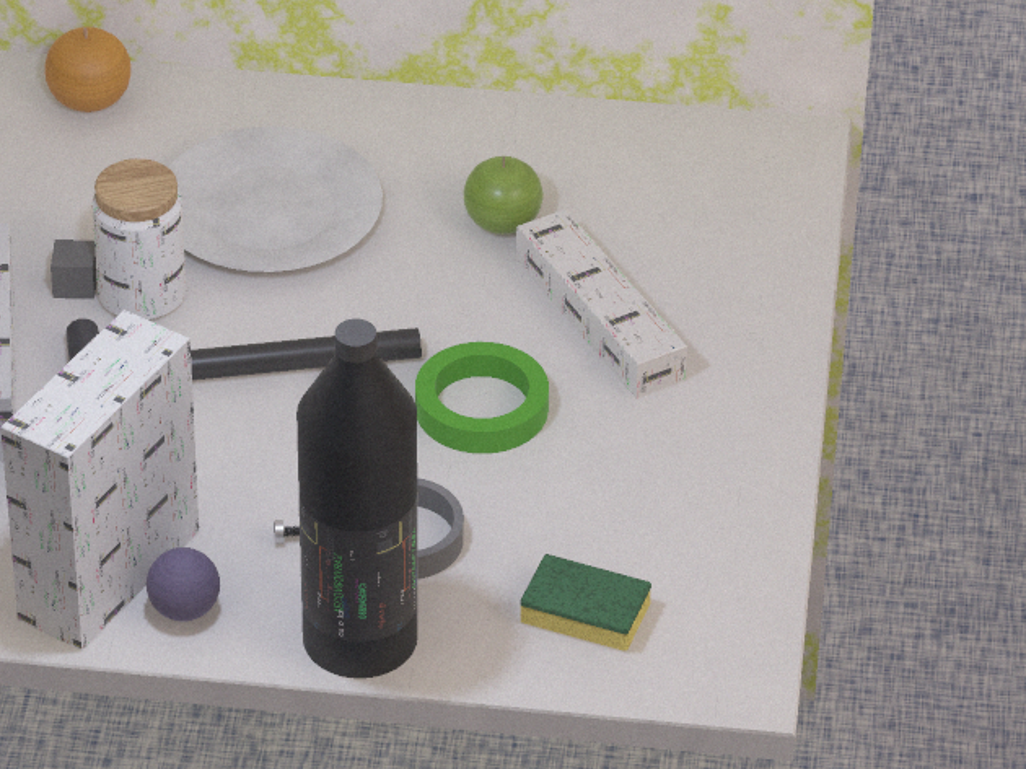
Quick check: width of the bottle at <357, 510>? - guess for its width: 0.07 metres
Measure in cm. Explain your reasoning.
Distance ≈ 321.3 cm
Opposite edges: (299, 499), (416, 498)
Span in pixels = √((416 - 299)² + (499 - 498)²) = 117 px
Focal length ≈ 4370 px
True span = distance × span in pixels / focal length = 321.3 × 117 / 4370 = 8.6 cm
